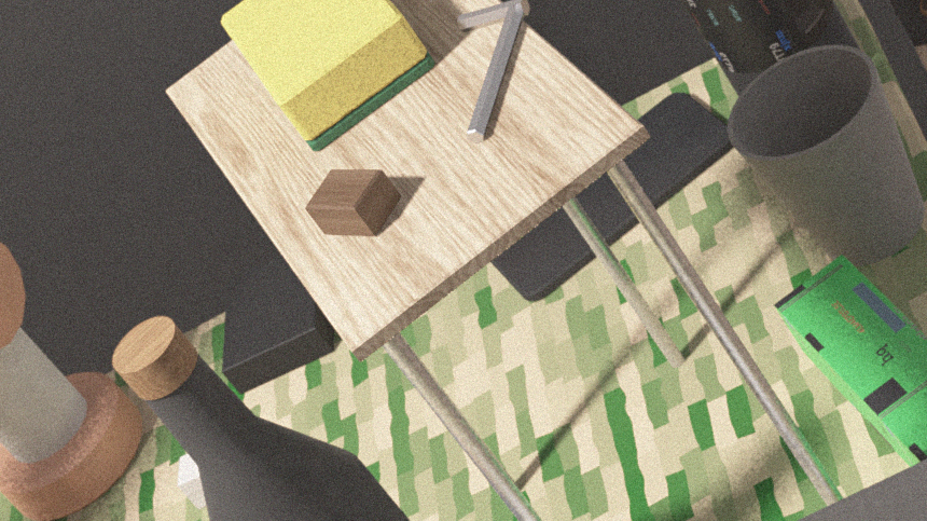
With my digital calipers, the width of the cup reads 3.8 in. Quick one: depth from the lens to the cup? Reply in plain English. The cup has a depth from the camera of 61.1 in.
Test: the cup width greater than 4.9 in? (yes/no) No.
